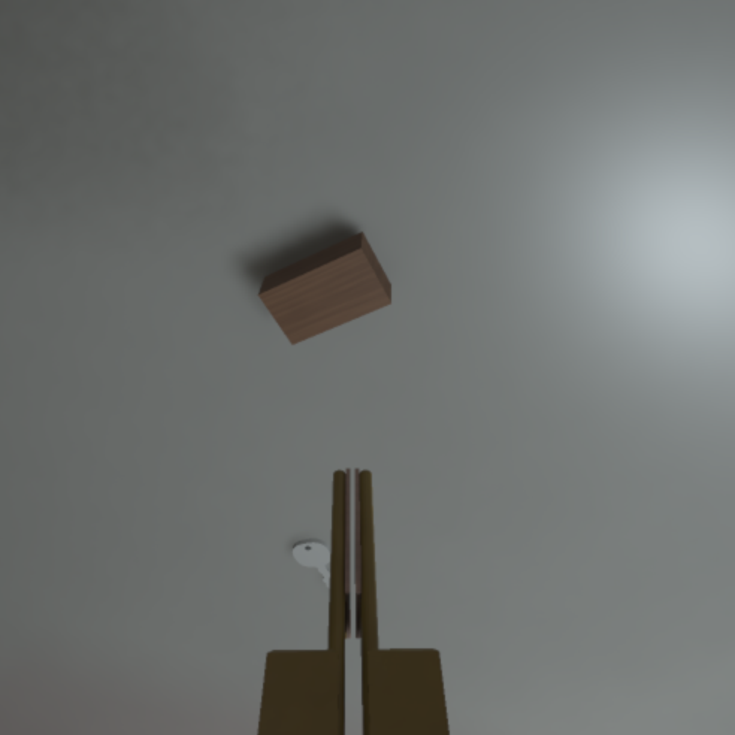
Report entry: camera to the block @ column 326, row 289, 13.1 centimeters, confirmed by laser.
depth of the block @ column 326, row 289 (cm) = 13.1
